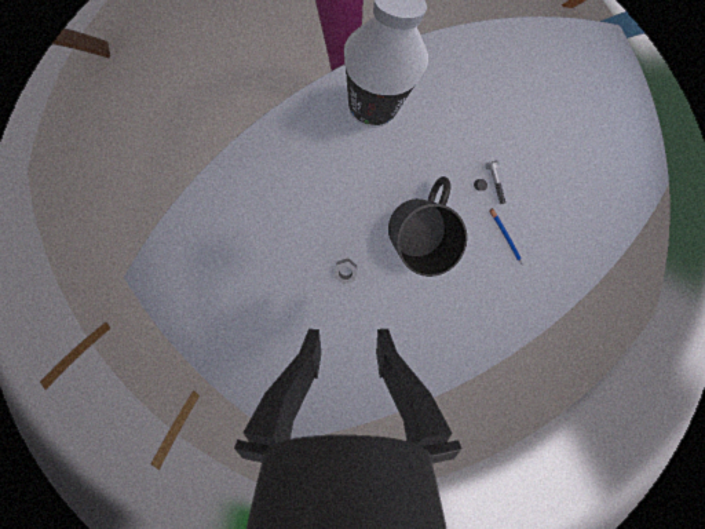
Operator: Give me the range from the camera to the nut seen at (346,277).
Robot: 35.1cm
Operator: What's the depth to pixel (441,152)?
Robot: 29.3cm
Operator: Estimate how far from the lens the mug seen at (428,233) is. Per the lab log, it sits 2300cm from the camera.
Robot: It looks closer to 33.2cm, so I'd double-check that 2300cm.
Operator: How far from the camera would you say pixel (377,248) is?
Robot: 34.5cm
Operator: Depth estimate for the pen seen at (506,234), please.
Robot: 32.4cm
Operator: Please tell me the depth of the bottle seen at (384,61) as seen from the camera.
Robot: 11.7cm
